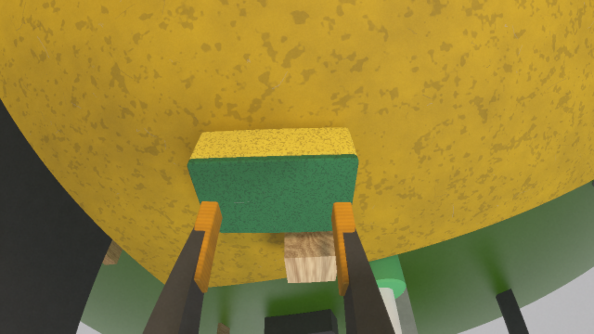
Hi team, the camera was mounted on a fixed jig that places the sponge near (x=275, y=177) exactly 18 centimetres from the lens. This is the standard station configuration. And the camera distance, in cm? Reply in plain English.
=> It's 18 centimetres, as stated.
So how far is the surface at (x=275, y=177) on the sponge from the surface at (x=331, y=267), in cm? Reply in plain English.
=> Straight line: 11.3 centimetres.
